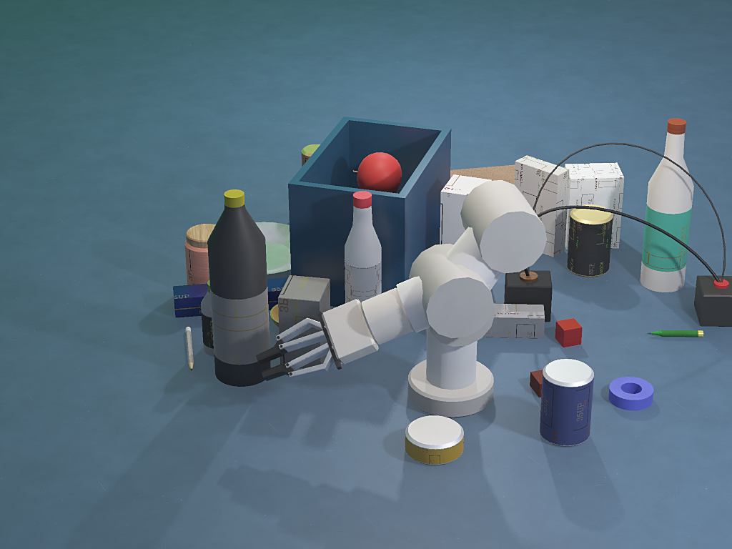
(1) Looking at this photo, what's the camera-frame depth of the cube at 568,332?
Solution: 2.55 metres
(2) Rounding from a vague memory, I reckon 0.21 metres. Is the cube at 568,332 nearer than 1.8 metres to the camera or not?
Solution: nope
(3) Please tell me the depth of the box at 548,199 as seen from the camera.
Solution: 2.8 metres
